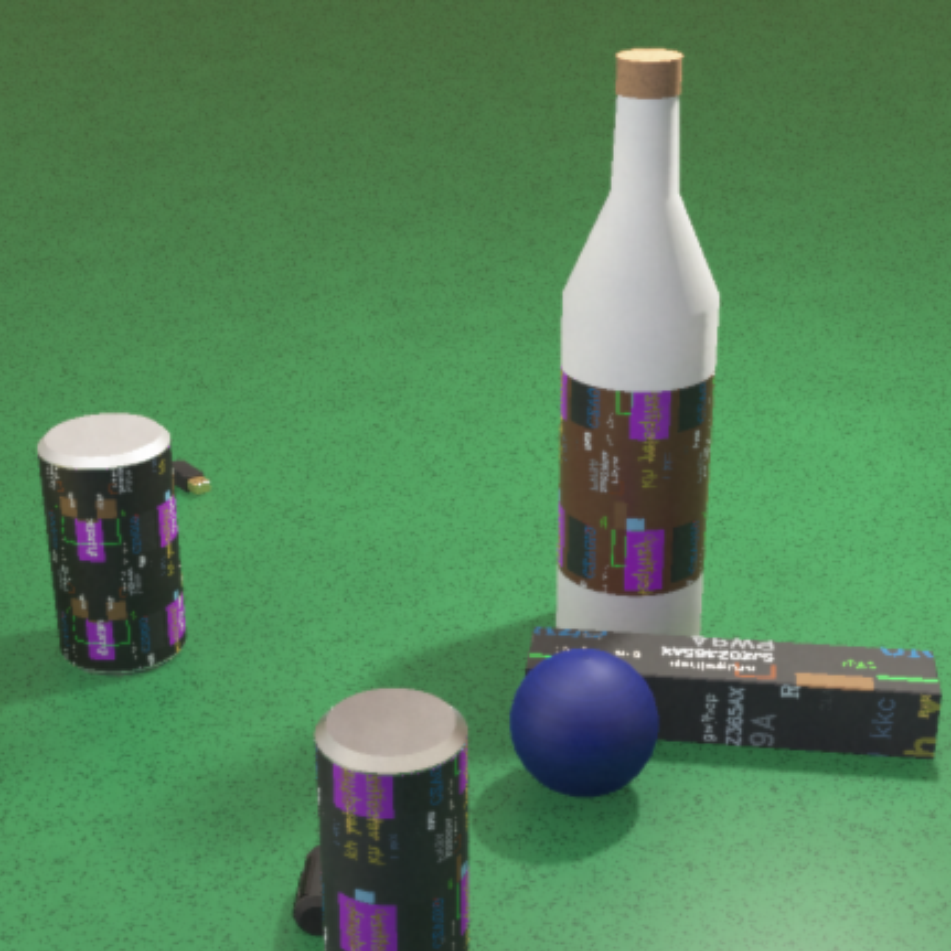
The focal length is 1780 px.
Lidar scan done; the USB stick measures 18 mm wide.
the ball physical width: 64 mm
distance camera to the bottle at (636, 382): 848 mm
